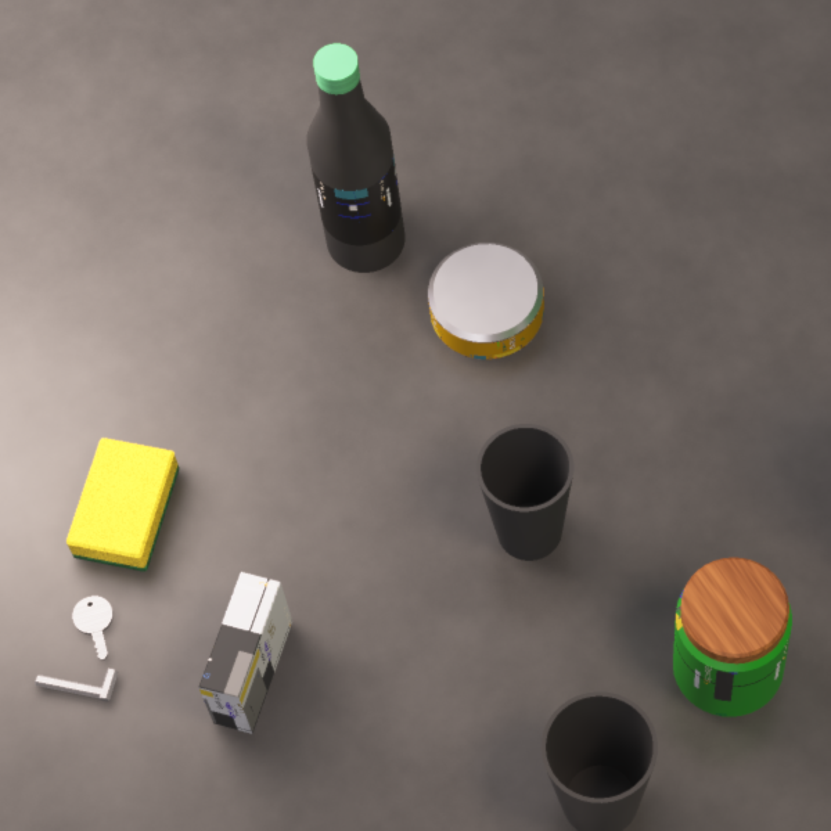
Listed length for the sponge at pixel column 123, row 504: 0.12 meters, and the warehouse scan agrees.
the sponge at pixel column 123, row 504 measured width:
0.08 meters
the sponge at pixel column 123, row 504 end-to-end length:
0.12 meters
